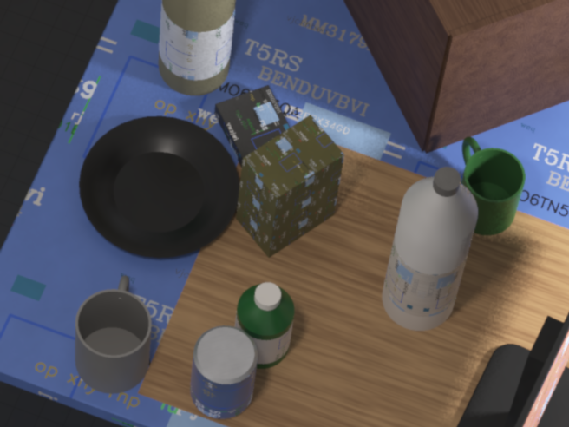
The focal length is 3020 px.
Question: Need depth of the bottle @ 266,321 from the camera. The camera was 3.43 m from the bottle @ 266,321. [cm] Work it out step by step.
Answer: Depth = 343.0 cm (your figure)
There's nothing to calculate: the depth is 343.0 cm.
